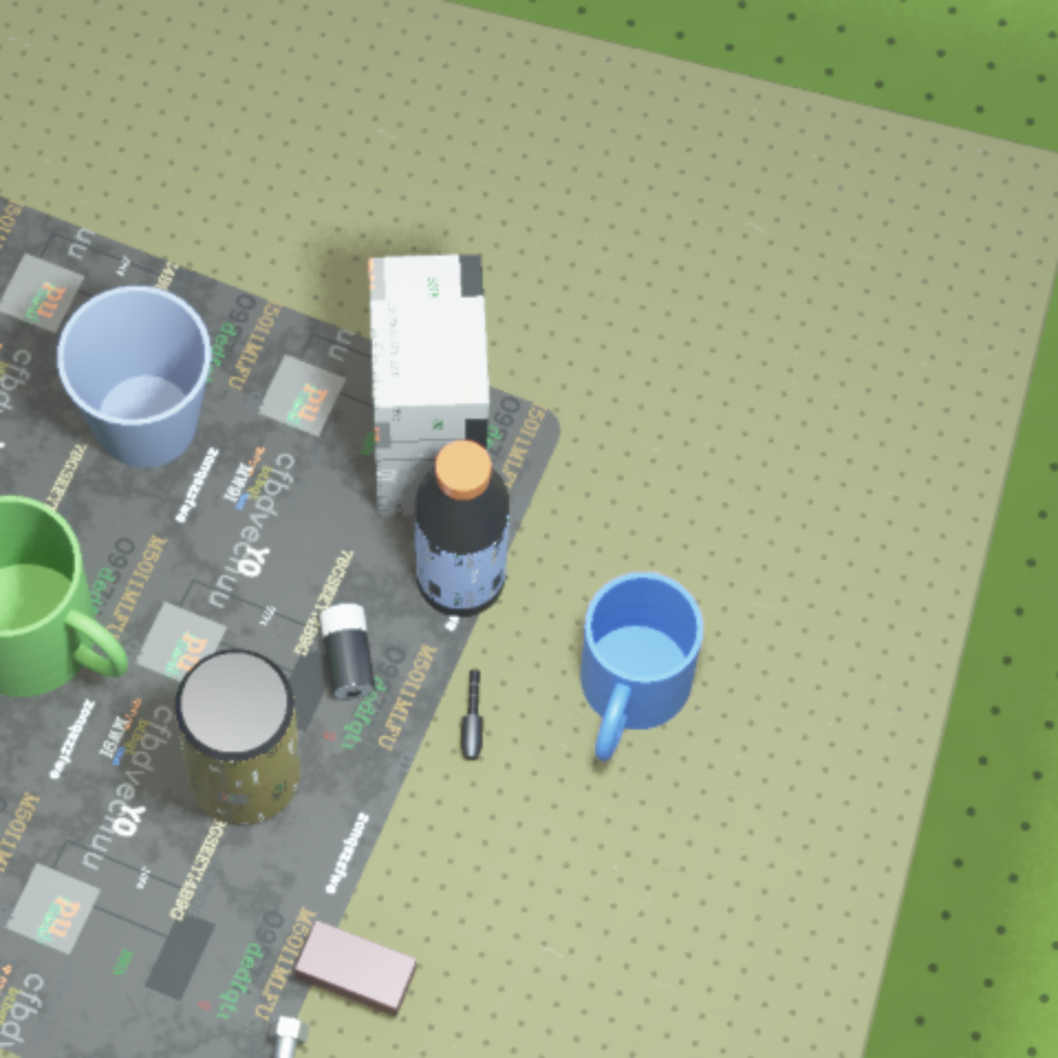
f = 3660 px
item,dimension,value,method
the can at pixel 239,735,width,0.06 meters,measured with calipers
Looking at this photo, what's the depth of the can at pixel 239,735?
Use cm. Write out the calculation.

Physical span = 6.0 cm (given)
Edge pixels: (181, 747), (296, 726)
Span in the image = √((296 - 181)² + (747 - 726)²) = 117 px
Depth = focal length · physical span / span in the image = 3660 · 6.0 / 117 = 187.7 cm
